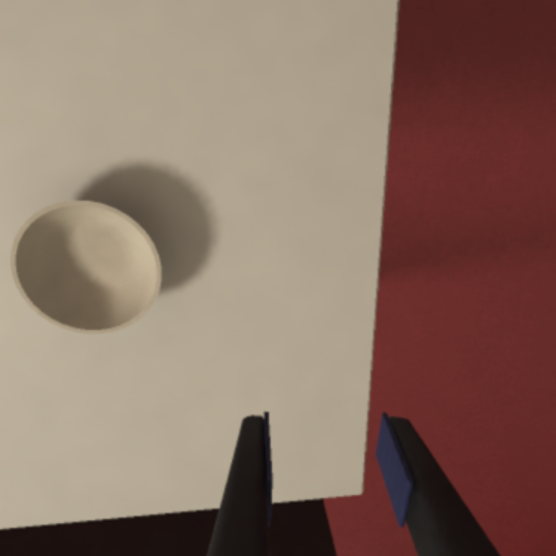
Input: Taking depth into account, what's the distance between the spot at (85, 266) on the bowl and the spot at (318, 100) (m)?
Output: The segment joining the spot at (85, 266) on the bowl and the spot at (318, 100) has a length of 0.188m.
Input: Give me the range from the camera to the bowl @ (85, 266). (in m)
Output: The scene depth at the bowl @ (85, 266) is 0.327m.
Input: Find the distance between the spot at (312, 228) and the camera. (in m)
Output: The camera is separated from the spot at (312, 228) by 0.34m.
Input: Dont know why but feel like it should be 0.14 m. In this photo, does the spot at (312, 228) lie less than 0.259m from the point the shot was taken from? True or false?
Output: false
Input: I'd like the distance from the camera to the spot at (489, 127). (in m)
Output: Measured from the camera, the spot at (489, 127) is 1.289m away.
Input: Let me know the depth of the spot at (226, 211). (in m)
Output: The z-distance from the camera to the spot at (226, 211) is 0.327m.
